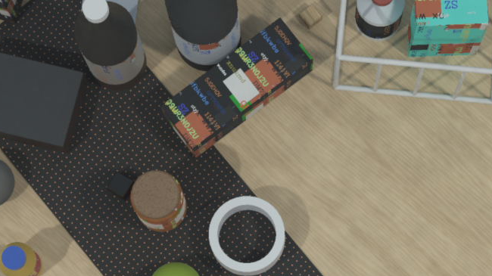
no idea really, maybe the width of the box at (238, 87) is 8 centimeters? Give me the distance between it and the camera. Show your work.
True span ≈ 8.1 cm
Edge pixels: (219, 62), (256, 111)
Span in the image = sqrt((256 - 219)^2 + (111 - 62)^2) = 61 px
Focal length ≈ 1860 px
Depth = focal length * true span / span in the image = 1860 * 8.1 / 61 = 247.0 cm
